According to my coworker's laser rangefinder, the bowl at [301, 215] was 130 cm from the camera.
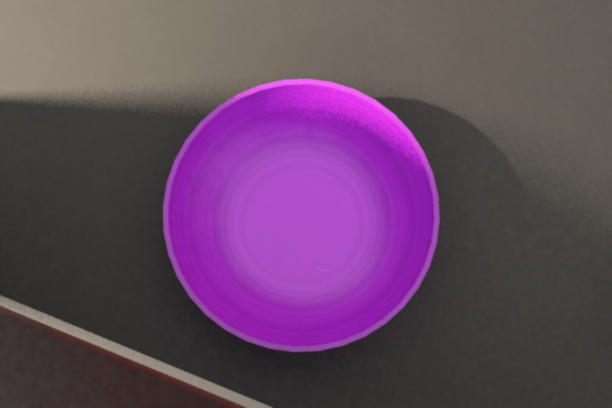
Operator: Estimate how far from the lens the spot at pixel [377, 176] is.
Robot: Roughly 129.6 cm
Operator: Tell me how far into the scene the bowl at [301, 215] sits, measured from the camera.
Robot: 130 cm
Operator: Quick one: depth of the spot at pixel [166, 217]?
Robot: Roughly 124.9 cm
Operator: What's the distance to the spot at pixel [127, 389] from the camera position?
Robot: Roughly 127.7 cm
